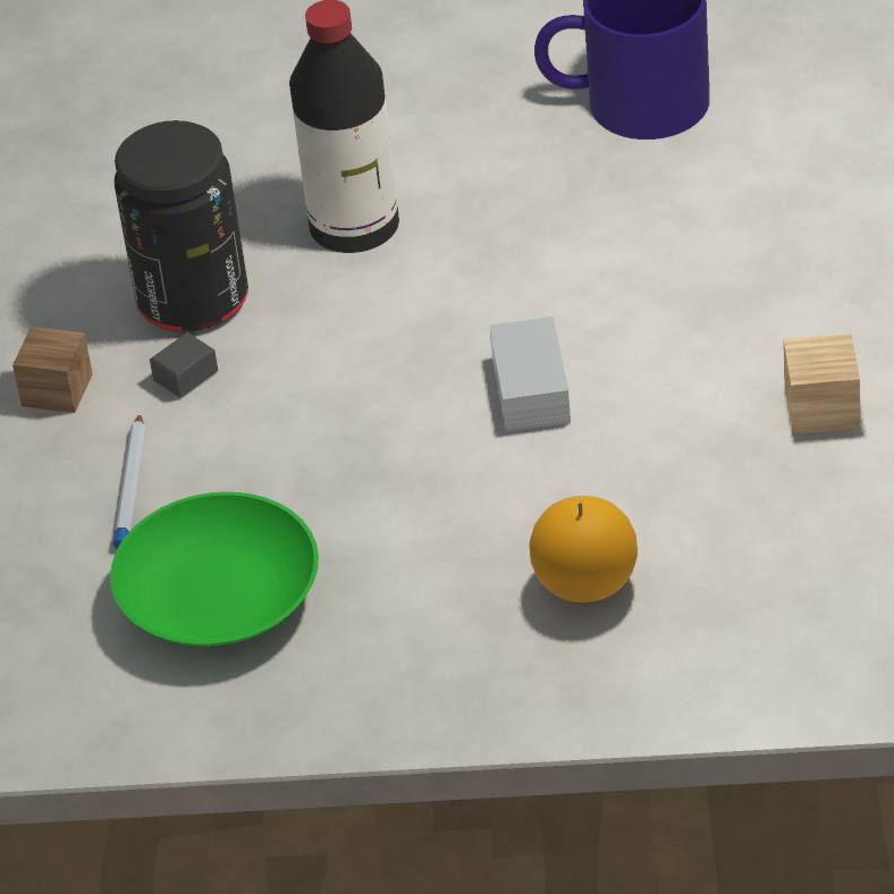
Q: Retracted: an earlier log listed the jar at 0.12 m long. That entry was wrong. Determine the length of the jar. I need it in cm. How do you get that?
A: Depth: about 245.3 cm
Edges: (162, 121), (197, 329)
Apparent size = sqrt((197 - 162)^2 + (329 - 121)^2) = 211 px
Focal length: about 3660 px
Actual size = depth * apparent size / focal length = 245.3 * 211 / 3660 = 14.1 cm
